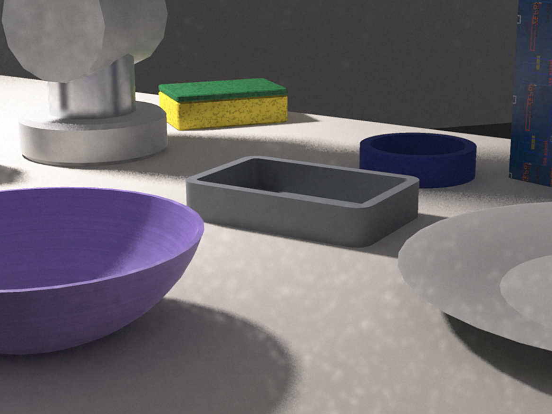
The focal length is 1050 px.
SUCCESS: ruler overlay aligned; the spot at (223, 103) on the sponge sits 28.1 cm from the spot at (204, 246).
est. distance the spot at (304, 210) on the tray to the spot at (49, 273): 12.8 cm
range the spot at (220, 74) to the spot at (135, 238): 242.3 cm
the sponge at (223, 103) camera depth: 76.4 cm
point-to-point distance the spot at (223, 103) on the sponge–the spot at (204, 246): 28.1 cm
